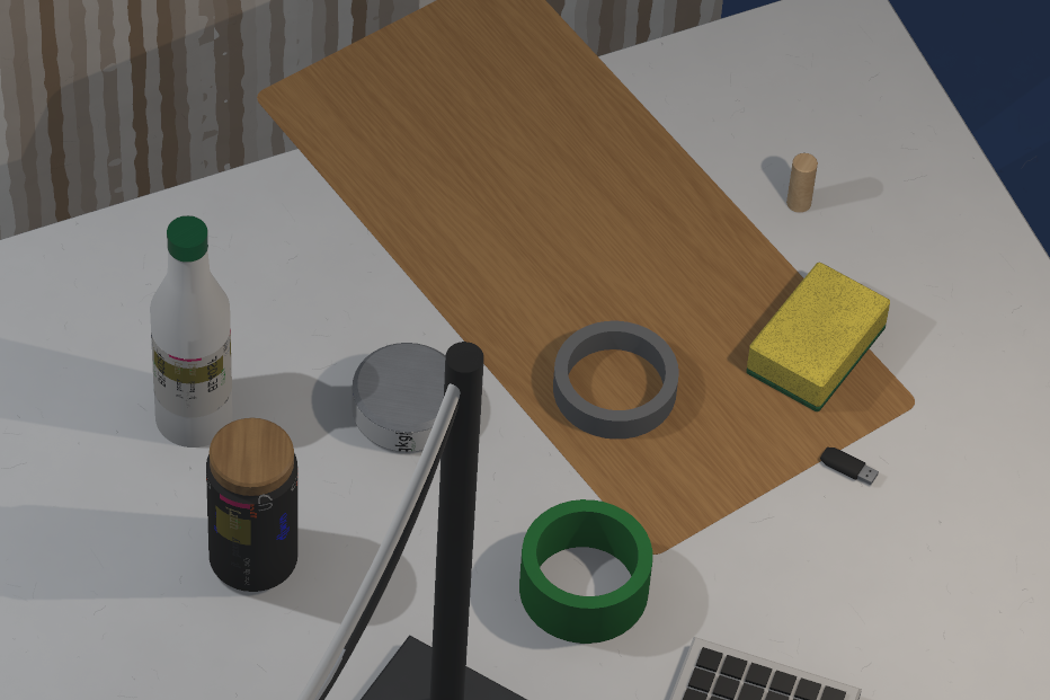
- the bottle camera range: 10.4 ft
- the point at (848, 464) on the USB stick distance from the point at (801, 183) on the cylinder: 0.8 ft
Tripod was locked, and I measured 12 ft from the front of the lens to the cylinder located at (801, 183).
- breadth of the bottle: 0.2 ft
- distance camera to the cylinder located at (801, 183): 12 ft
